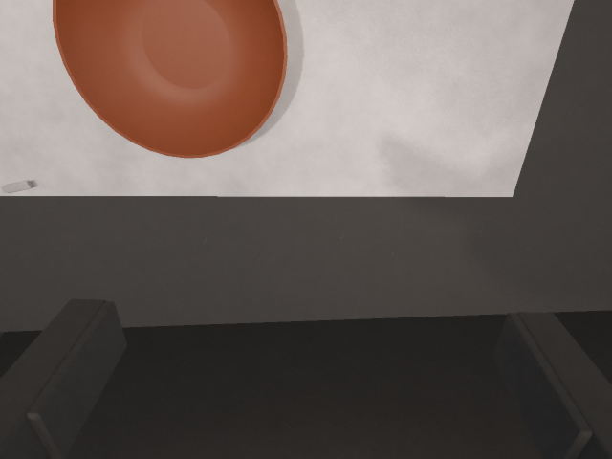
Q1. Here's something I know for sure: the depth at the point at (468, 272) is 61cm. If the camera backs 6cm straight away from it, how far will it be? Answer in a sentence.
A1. Going by the figure you gave, it's 67cm.

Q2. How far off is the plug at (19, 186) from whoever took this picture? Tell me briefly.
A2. Depth: 52.1cm.

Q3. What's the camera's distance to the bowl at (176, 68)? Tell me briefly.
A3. Depth: 44.6cm.

